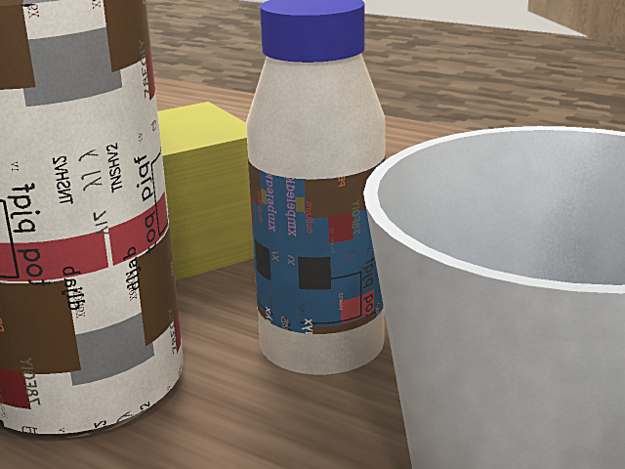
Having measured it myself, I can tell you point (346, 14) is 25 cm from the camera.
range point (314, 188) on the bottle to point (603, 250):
8 cm
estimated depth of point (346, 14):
25 cm
